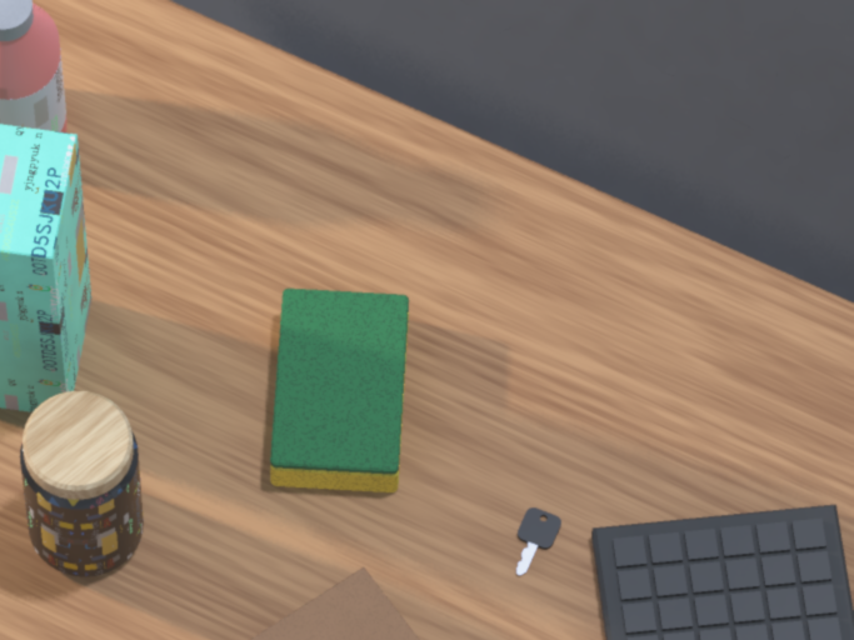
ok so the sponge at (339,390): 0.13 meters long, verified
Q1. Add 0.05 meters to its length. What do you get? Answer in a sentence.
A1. That would be 0.18 meters.

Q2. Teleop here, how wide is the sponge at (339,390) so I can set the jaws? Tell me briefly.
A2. 0.08 meters

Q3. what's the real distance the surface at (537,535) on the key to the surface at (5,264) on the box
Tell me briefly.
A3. Straight line: 0.4 meters.

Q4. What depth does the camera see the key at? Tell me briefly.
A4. 3.34 meters from the camera.

